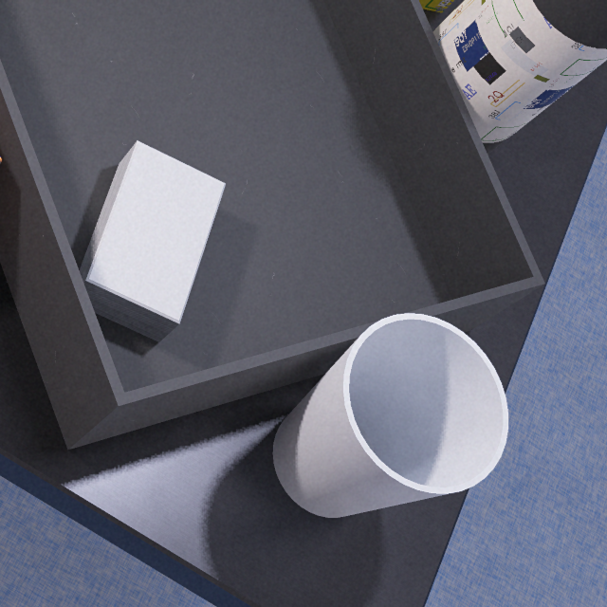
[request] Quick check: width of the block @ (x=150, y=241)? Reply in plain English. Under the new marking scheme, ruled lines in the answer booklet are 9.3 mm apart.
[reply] roughly 56 mm
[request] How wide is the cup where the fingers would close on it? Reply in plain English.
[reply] Around 84 mm, I'd say.
